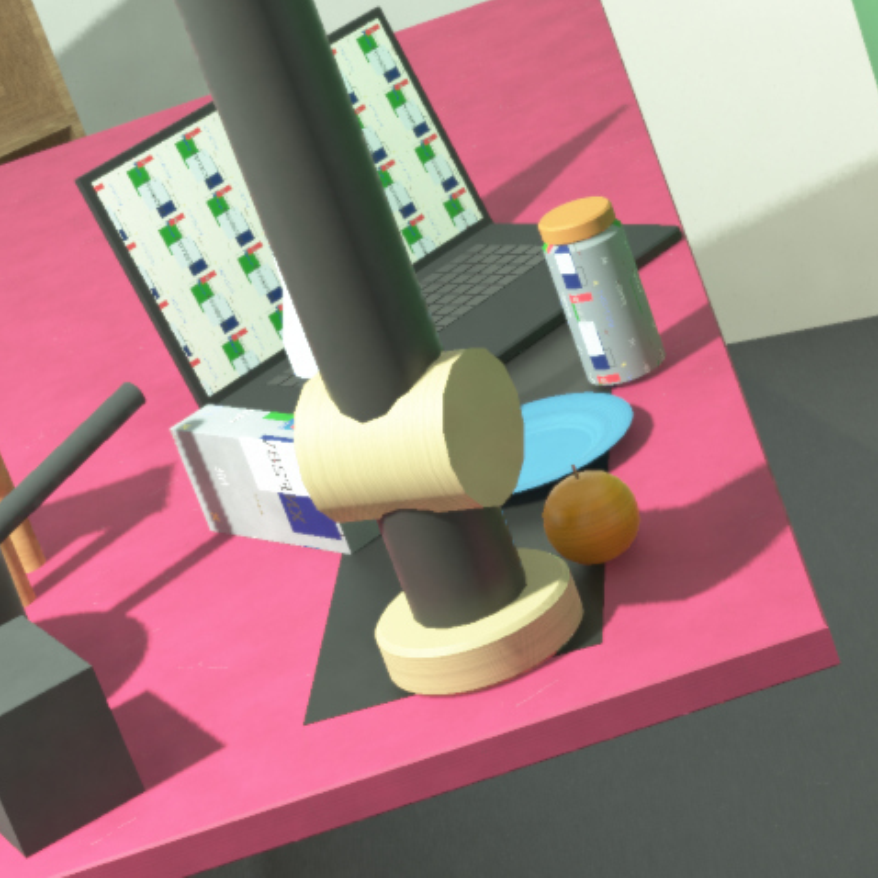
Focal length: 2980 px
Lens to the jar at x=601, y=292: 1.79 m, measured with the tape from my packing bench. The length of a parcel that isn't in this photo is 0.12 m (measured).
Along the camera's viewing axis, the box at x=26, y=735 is 1.49 m out.
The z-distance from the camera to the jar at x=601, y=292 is 1.79 m.
